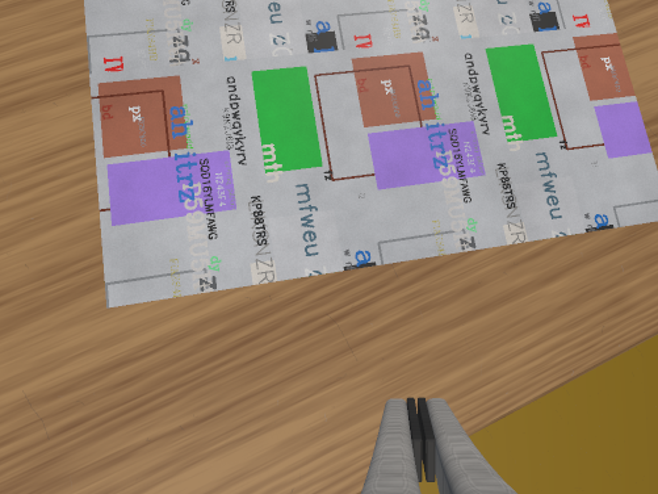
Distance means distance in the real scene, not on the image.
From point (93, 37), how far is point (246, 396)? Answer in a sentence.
In the real scene, point (93, 37) and point (246, 396) are separated by 8 inches, point to point.
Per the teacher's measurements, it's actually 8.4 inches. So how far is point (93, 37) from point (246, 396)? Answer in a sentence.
From point (93, 37) to point (246, 396) it is 8.4 inches.
